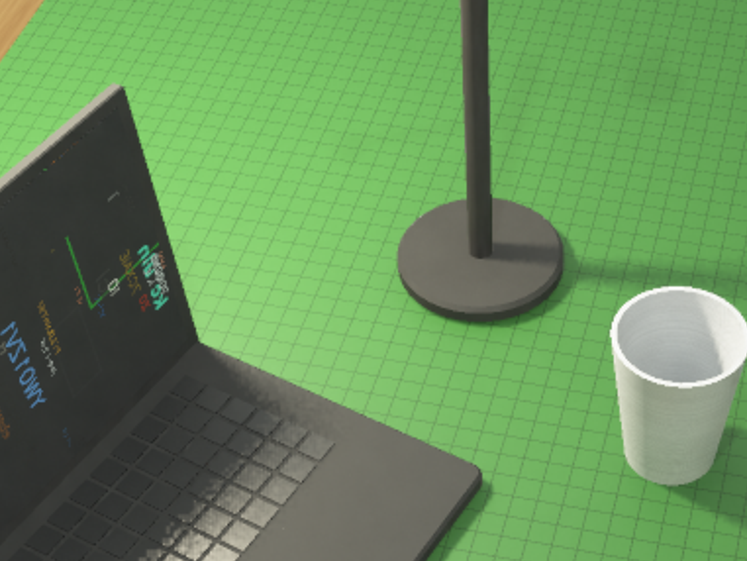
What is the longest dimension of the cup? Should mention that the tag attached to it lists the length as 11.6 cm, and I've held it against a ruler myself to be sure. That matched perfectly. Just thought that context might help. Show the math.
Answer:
True size: about 11.6 cm (your figure)
Answer: 11.6 cm
